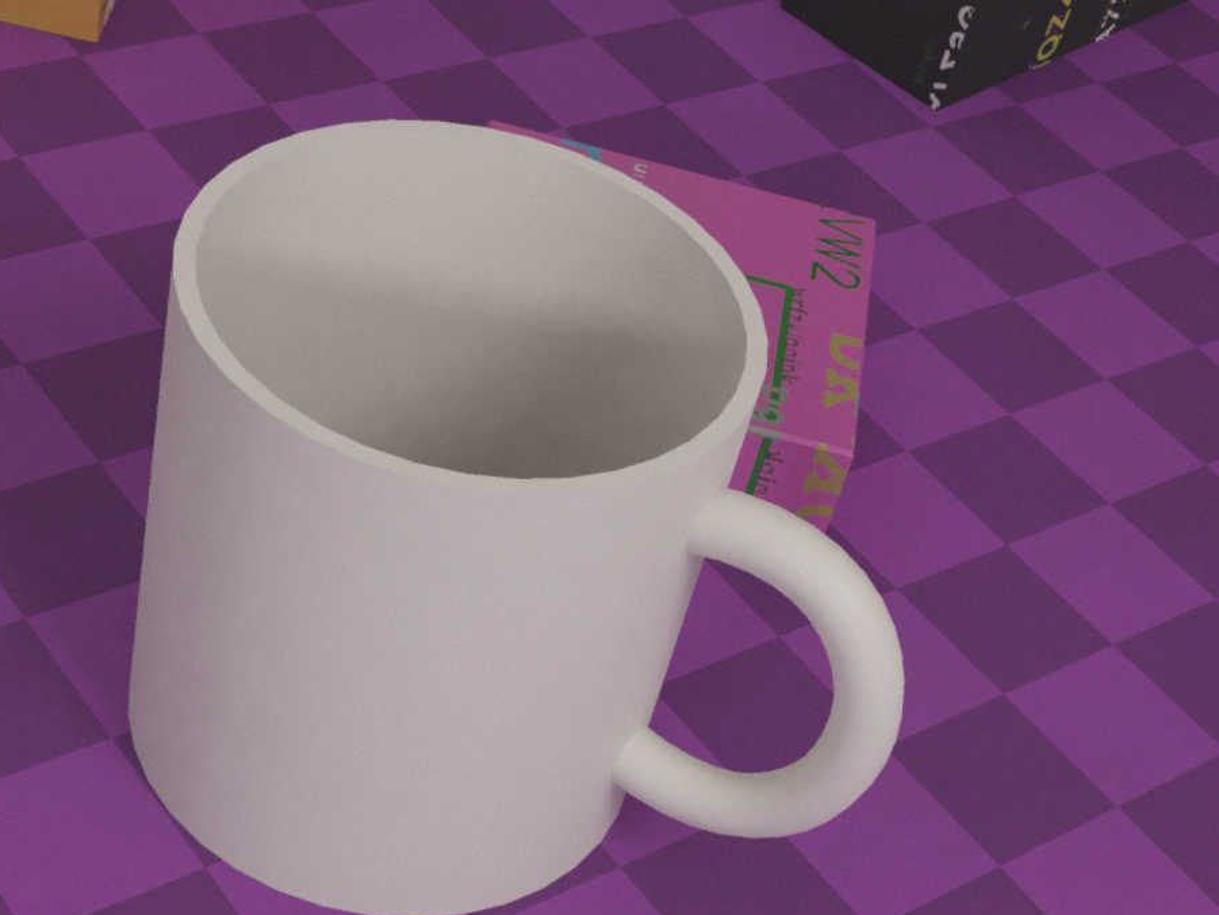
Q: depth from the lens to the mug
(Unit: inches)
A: 12.2
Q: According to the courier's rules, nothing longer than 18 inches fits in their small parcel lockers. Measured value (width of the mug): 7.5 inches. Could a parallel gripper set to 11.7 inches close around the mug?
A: yes
